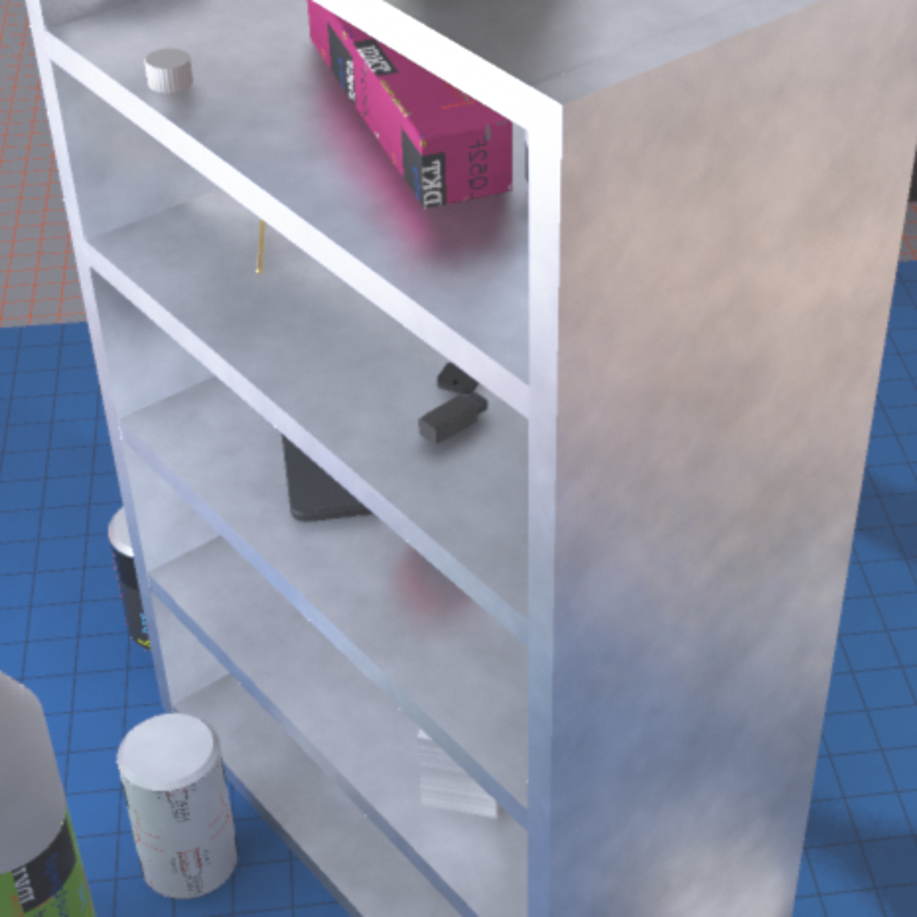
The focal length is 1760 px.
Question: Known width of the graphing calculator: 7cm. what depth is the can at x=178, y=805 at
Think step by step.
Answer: Actual size ≈ 6.3 cm
Edges: (130, 814), (227, 798)
Size in pixels = √((227 − 130)² + (814 − 798)²) = 98 px
Depth = focal length × actual size / size in pixels = 1760 × 6.3 / 98 = 113.1 cm
